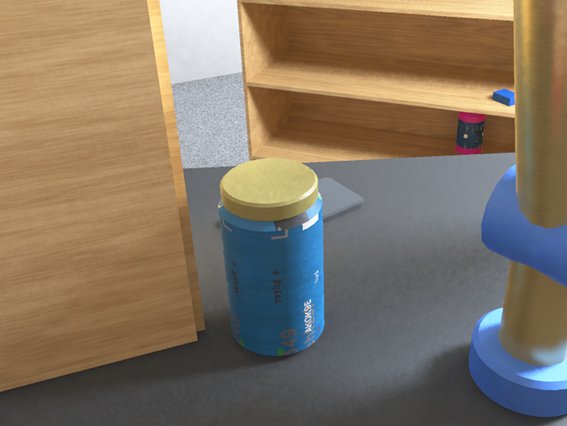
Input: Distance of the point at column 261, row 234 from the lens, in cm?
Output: 46.2 centimetres, roughly.
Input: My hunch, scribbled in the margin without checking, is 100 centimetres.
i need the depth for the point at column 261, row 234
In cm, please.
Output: Maybe 46.2 centimetres.
